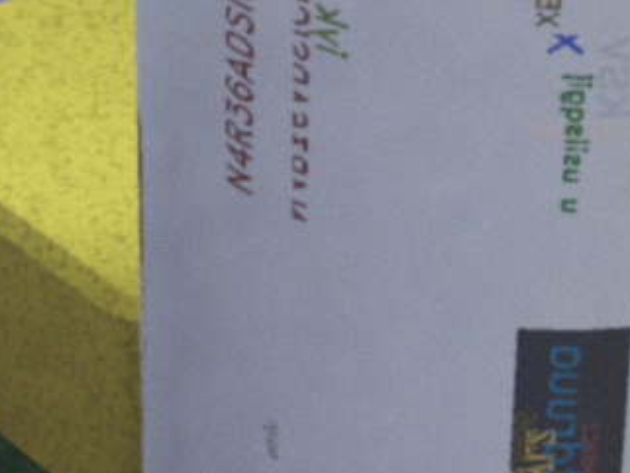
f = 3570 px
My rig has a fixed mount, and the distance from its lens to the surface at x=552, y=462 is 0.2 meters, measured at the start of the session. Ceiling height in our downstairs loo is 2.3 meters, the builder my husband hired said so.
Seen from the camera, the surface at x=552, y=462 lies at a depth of 0.2 meters.
